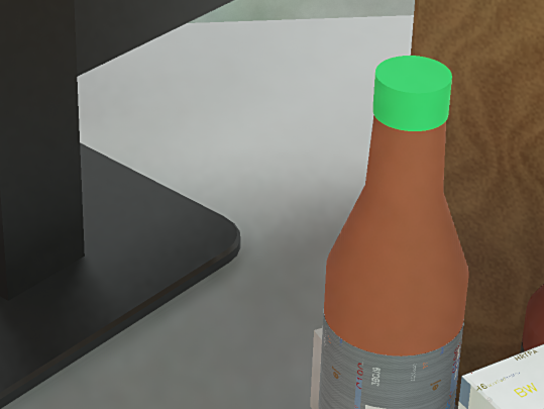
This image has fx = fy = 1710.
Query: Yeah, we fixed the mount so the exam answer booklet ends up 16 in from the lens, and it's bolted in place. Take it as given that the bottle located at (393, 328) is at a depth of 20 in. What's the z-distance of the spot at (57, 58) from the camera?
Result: 24.7 in
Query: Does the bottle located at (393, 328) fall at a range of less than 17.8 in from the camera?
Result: no
